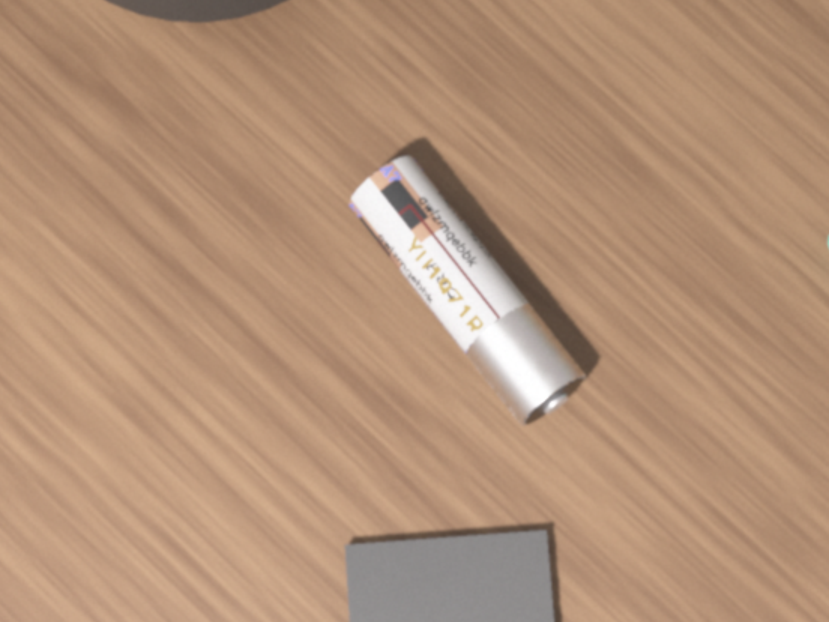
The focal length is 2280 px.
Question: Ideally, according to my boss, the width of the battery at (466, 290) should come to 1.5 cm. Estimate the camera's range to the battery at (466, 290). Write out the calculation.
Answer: Physical size: about 1.8 cm
Edge pixels: (435, 314), (497, 265)
Size in the image = sqrt((497 - 435)^2 + (314 - 265)^2) = 79 px
Distance from the camera = focal length * physical size / size in the image = 2280 * 1.8 / 79 = 51.9 cm
